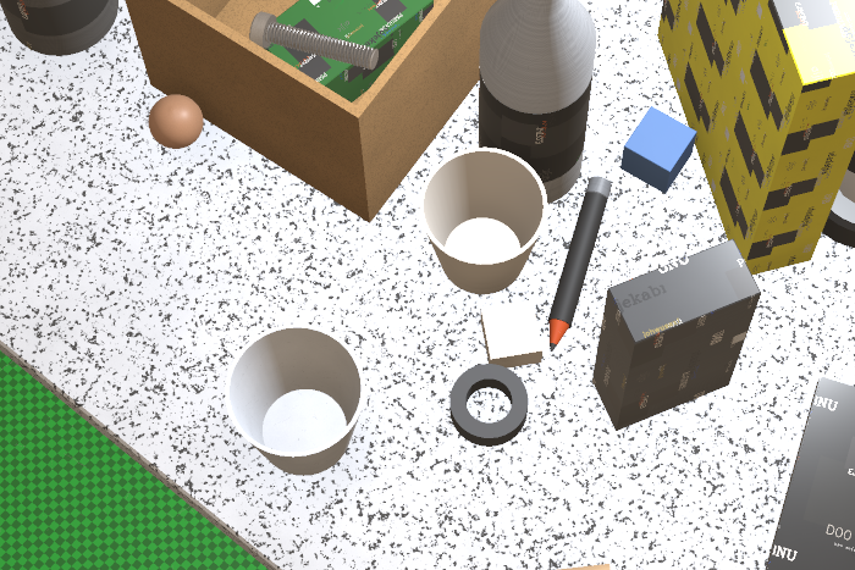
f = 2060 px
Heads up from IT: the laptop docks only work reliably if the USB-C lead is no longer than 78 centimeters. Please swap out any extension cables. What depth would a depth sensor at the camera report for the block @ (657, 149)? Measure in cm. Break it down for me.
True span ≈ 4.3 cm
Edges: (632, 135), (684, 164)
Span in the image = √((684 - 632)² + (164 - 135)²) = 60 px
Distance = focal length × true span / span in the image = 2060 × 4.3 / 60 = 147.6 cm
